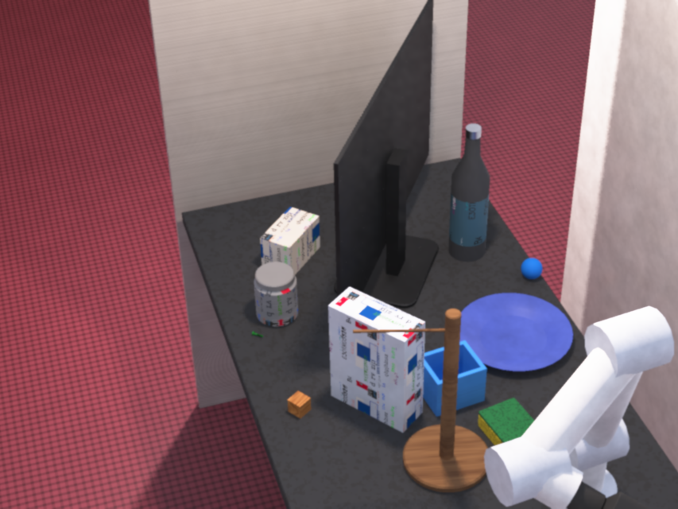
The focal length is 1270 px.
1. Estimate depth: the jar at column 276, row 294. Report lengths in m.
approximately 2.4 m
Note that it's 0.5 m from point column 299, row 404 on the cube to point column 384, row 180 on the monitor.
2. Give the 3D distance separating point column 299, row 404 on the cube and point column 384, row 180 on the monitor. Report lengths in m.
0.5 m
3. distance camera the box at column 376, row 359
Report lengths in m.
approximately 2.4 m
